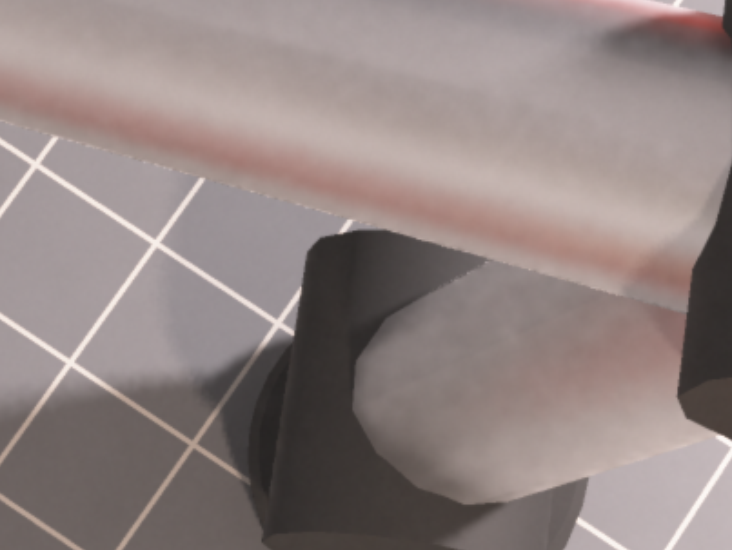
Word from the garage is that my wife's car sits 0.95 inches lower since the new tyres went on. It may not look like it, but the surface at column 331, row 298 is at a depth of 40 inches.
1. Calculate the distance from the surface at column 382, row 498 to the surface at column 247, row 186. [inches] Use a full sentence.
A string stretched from the surface at column 382, row 498 to the surface at column 247, row 186 would measure 8.2 inches.
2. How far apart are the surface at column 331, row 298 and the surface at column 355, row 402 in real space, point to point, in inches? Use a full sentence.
The direct distance between the surface at column 331, row 298 and the surface at column 355, row 402 works out to 1.8 inches.
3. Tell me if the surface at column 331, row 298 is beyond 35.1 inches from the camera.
yes
